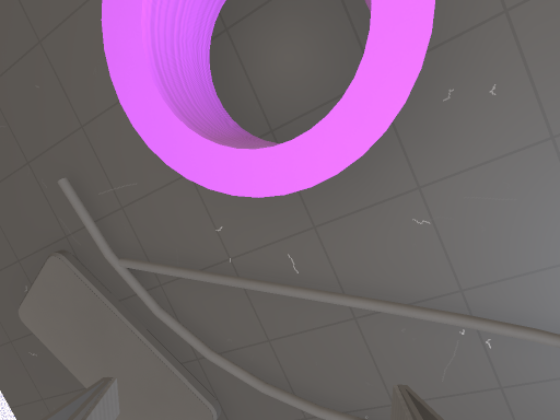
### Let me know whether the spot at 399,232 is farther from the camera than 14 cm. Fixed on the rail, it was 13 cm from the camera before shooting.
no

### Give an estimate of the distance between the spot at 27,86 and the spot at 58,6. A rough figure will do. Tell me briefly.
Straight line: 4 cm.

